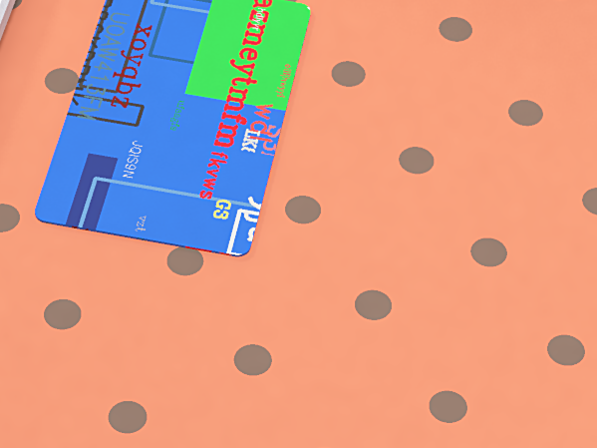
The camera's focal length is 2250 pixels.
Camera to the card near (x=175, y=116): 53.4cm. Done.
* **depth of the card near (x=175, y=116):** 53.4cm.
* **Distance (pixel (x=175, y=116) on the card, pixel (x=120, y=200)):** 2.9cm.
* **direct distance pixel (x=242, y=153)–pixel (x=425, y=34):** 6cm.
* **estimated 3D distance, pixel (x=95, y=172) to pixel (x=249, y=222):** 3.9cm.
